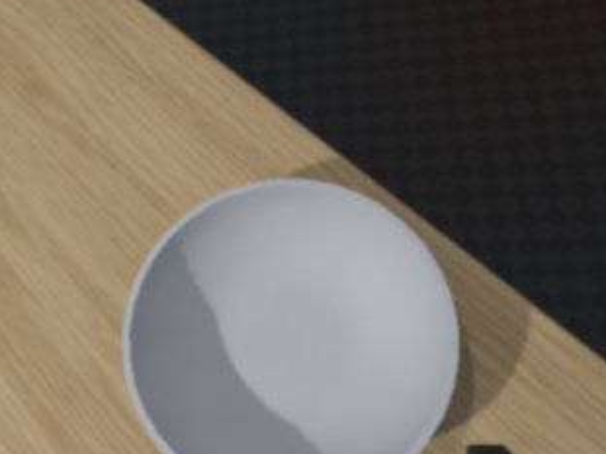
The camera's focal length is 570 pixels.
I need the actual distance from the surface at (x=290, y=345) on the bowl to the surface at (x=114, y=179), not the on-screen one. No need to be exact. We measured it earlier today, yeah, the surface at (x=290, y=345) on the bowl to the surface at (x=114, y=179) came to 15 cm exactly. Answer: 15 cm
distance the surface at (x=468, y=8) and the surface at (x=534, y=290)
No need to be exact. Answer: roughly 68 cm
